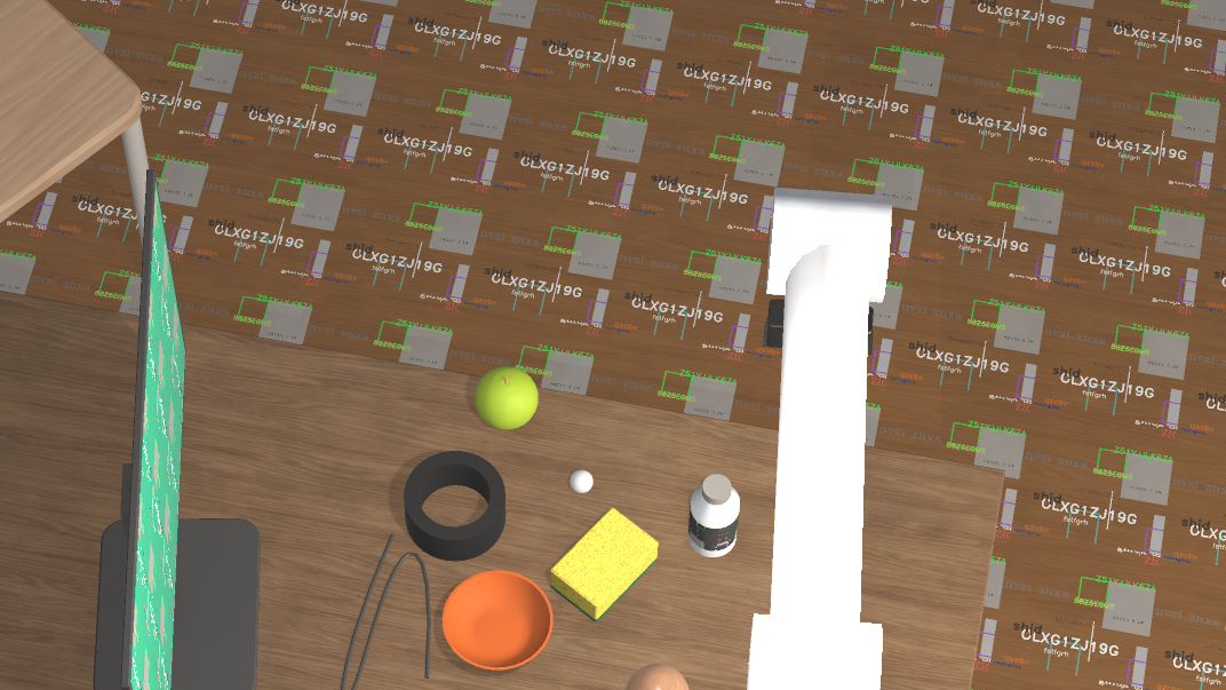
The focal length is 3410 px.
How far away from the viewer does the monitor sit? 3.5 meters, roughly.
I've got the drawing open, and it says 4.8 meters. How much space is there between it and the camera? The depth is 4.8 meters.
